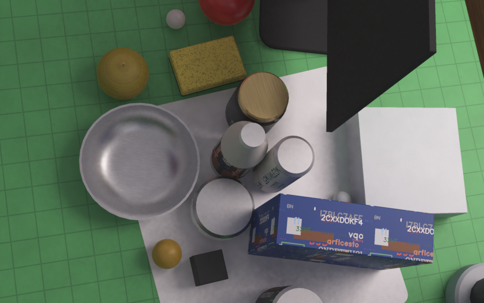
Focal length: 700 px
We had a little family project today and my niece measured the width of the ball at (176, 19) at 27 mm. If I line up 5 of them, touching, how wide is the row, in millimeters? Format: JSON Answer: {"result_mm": 135}
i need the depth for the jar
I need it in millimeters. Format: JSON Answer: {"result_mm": 925}
